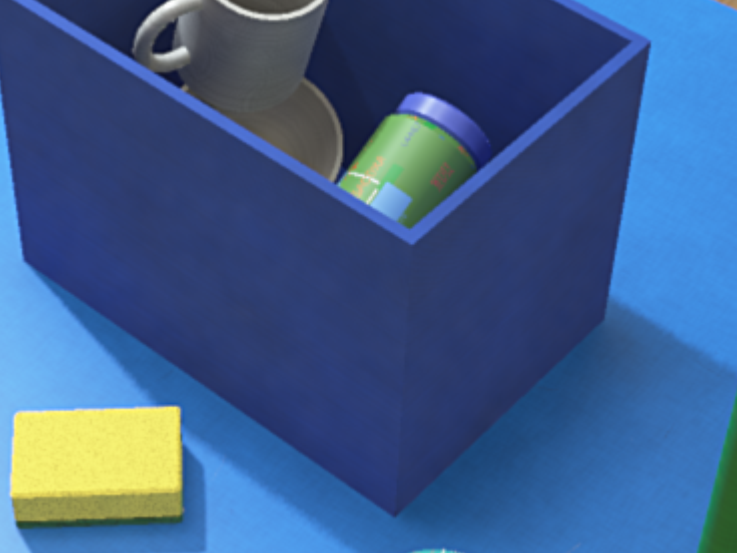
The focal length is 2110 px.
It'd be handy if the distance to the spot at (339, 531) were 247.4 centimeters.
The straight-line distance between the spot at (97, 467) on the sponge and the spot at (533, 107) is 32 centimeters.
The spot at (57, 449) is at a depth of 116.5 centimeters.
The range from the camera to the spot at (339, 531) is 117.2 centimeters.
